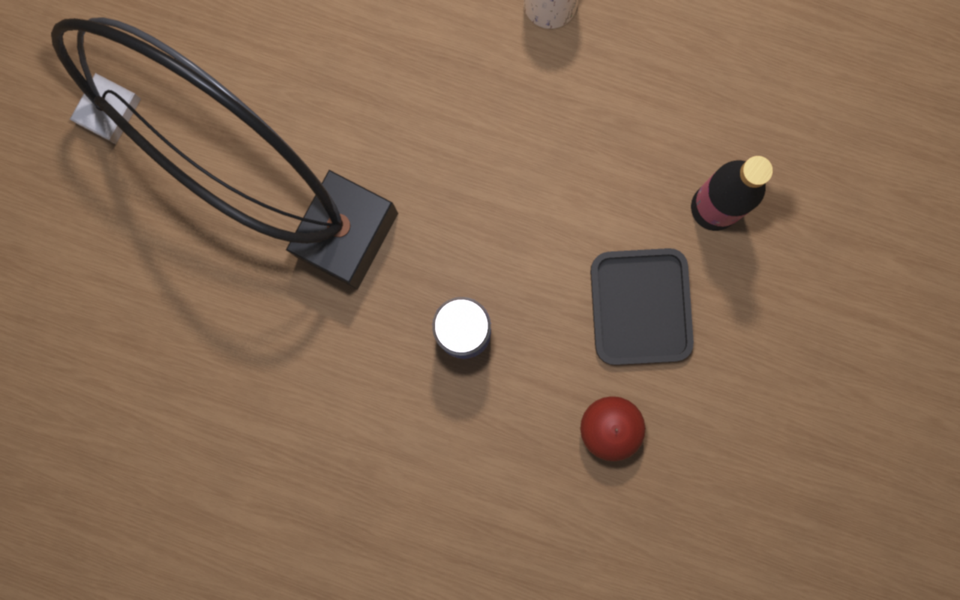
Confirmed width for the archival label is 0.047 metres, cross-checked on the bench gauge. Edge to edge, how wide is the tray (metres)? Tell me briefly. Just about 0.12 metres.
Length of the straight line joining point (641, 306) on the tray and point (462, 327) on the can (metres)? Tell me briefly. Somewhere around 0.25 metres.
